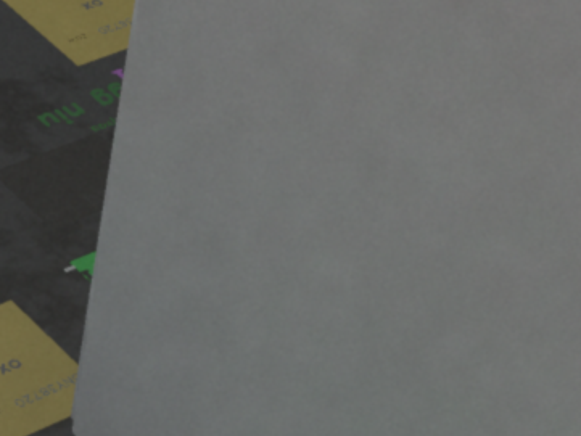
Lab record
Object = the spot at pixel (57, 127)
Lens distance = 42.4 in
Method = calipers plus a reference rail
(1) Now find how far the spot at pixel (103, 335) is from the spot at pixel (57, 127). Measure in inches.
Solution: Straight line: 7 in.
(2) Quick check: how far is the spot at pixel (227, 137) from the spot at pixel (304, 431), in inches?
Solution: It comes to 3.4 in.
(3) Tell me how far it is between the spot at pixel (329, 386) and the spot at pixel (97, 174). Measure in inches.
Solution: Straight line: 10.7 in.
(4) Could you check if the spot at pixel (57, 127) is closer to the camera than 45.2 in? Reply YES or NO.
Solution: YES
